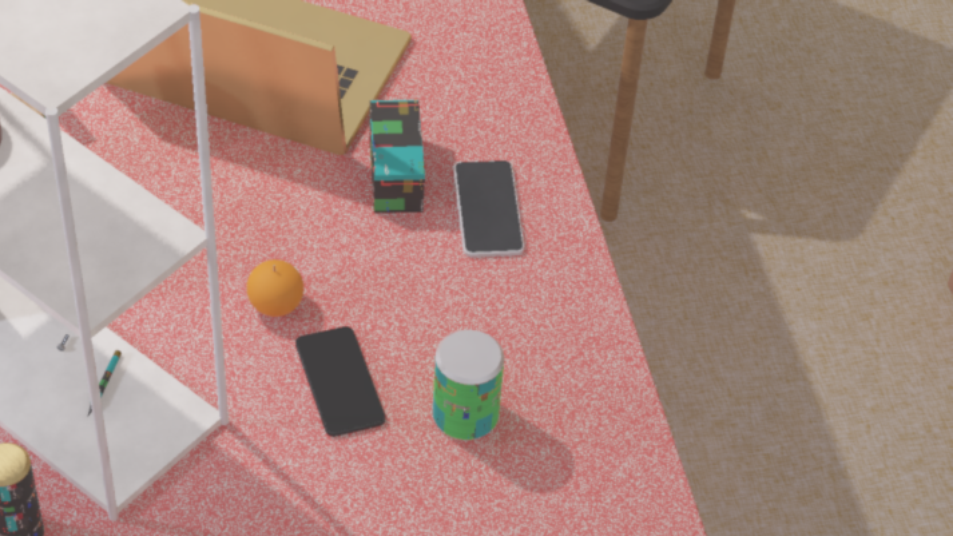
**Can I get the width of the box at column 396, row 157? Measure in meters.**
0.06 m.

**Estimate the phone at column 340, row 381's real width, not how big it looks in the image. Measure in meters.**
0.07 m.

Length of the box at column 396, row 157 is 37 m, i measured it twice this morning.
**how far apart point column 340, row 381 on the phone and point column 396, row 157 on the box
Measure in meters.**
0.3 m.

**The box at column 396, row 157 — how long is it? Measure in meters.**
That 37 m doesn't fit this picture. I'd estimate 0.14 m.

